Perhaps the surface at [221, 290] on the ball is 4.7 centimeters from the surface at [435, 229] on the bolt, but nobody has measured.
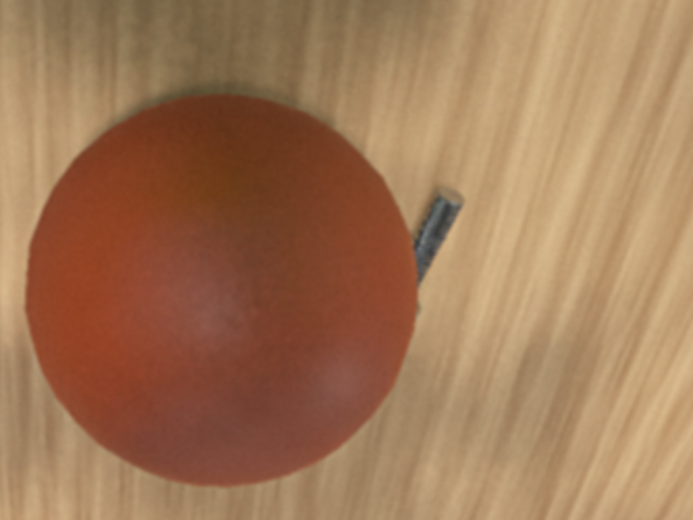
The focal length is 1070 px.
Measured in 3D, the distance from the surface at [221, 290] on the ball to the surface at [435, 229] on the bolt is 6.6 centimeters.
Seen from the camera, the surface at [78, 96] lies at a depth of 16.3 centimeters.
